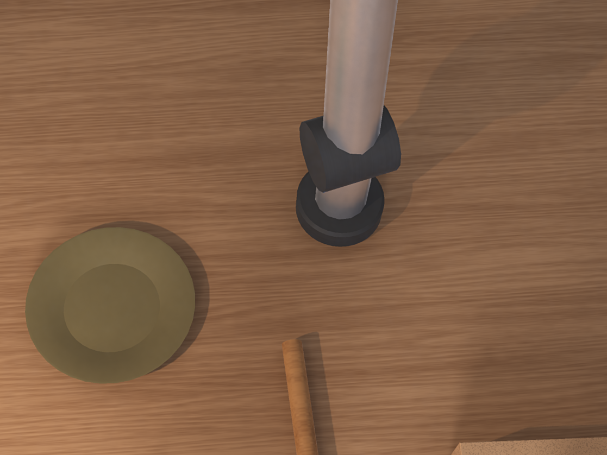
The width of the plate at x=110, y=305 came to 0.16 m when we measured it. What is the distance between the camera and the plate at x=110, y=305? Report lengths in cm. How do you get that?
Actual span ≈ 16.0 cm (given)
Edge pixels: (25, 305), (194, 305)
Span in the image = 194 - 25 = 169 px
Focal length ≈ 1020 px
Distance = focal length * actual span / span in the image = 1020 * 16.0 / 169 = 96.6 cm
